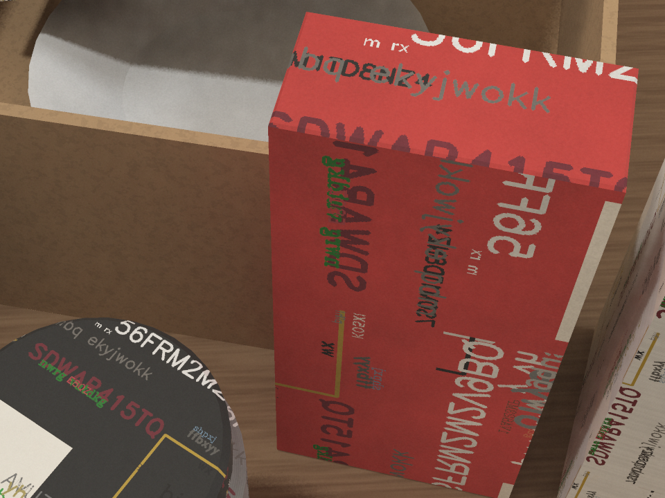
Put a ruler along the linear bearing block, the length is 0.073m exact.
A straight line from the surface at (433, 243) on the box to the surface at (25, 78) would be 0.289m long.
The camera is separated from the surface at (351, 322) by 0.347m.
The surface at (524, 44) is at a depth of 0.549m.
